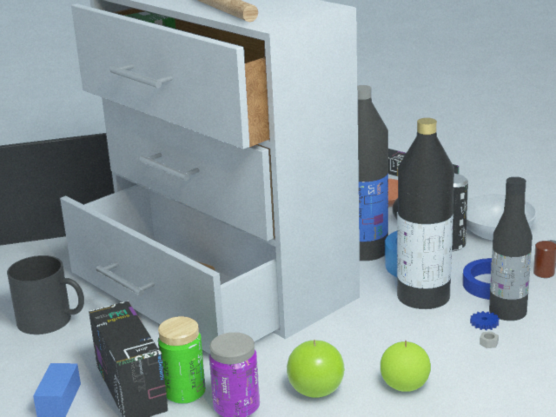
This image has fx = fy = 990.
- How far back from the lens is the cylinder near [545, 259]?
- 1.67 m
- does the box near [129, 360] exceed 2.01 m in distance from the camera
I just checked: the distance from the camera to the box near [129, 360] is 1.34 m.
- No
